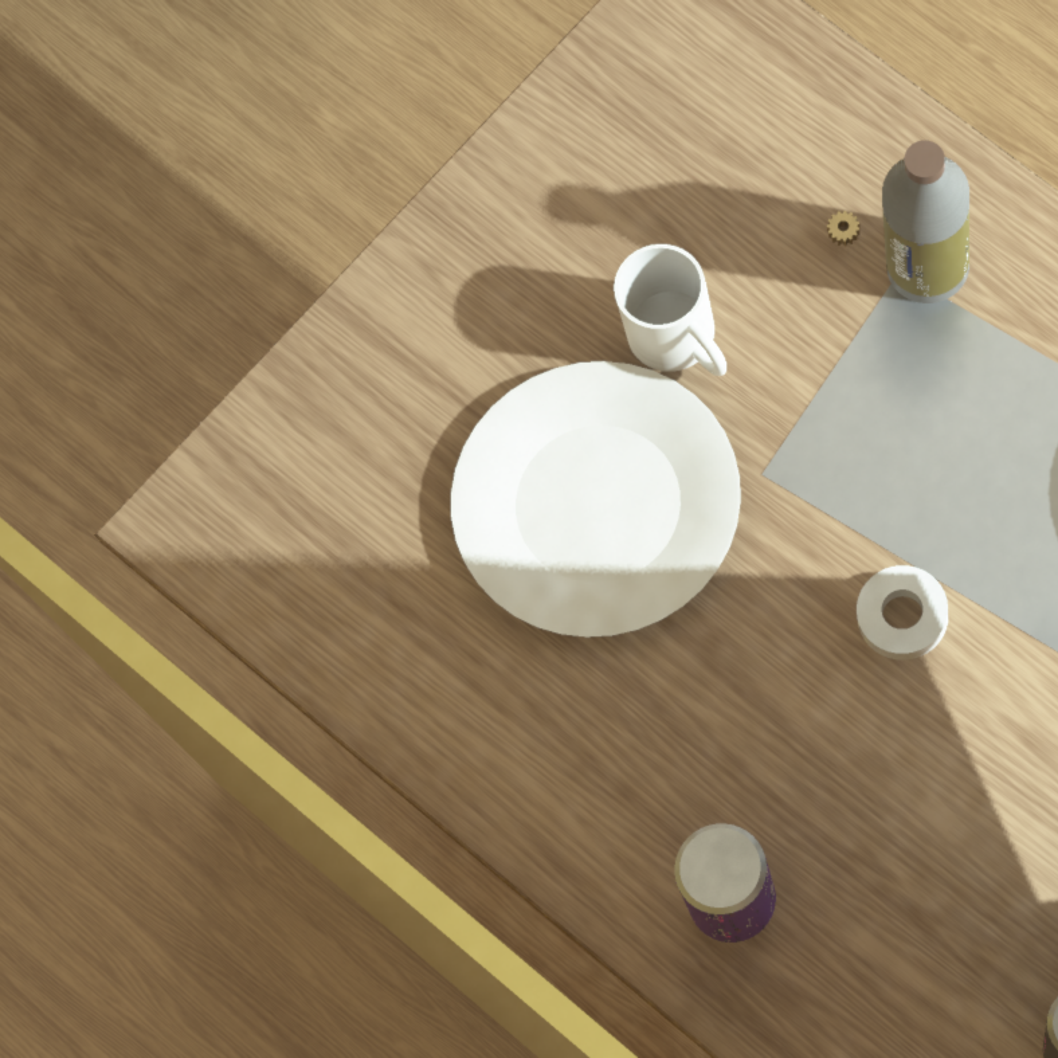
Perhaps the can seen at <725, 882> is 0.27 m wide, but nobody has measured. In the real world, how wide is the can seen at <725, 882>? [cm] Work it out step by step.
Distance ≈ 223.1 cm
Edge pixels: (683, 900), (767, 866)
Size in pixels = √((767 − 683)² + (900 − 866)²) = 91 px
Focal length ≈ 3120 px
Real size = distance × size in pixels / focal length = 223.1 × 91 / 3120 = 6.5 cm
